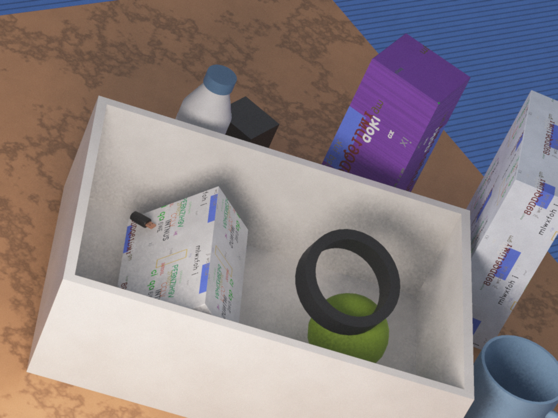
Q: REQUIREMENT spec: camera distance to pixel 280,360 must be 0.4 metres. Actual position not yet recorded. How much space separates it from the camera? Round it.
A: That's 1.9 metres.
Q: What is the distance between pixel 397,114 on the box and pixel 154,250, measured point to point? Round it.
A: They're about 0.3 metres apart.
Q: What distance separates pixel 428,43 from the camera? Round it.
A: Looks like 4.2 metres.
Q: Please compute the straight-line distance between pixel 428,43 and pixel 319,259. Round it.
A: About 2.1 metres apart.
